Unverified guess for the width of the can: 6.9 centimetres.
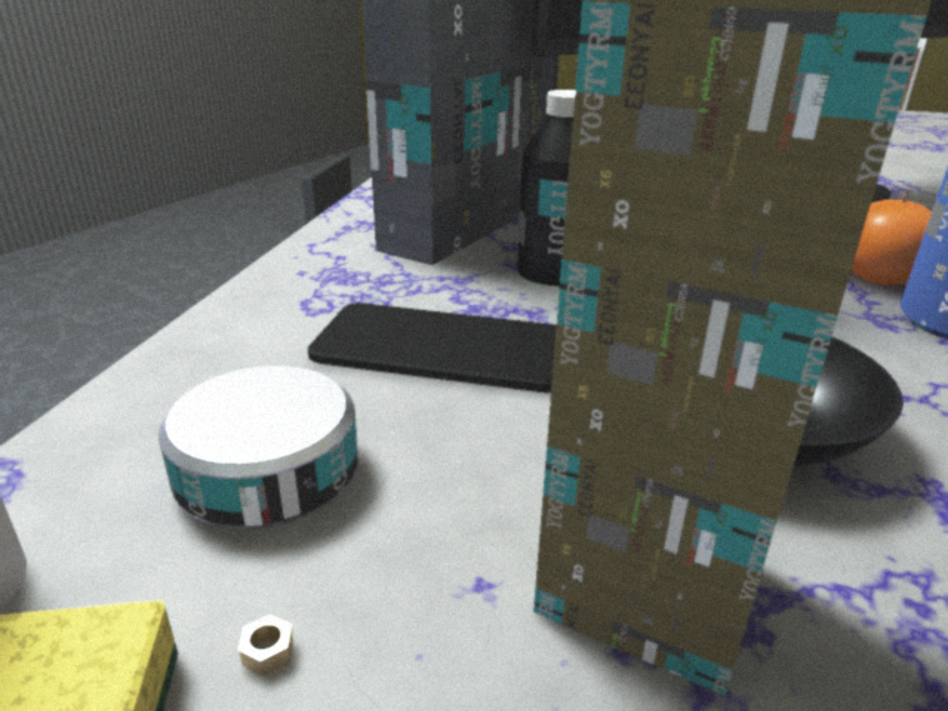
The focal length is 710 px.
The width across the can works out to 7.9 centimetres.
